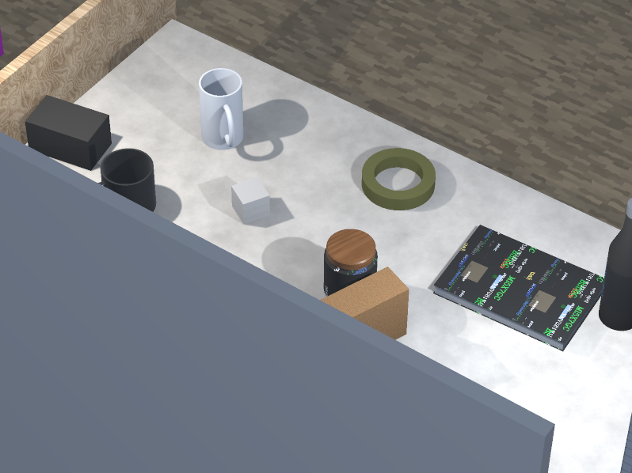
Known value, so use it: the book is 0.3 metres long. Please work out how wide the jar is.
0.1 metres
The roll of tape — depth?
That's 4.14 metres.
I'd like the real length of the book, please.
0.3 metres.
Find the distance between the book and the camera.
The camera is 3.96 metres from the book.
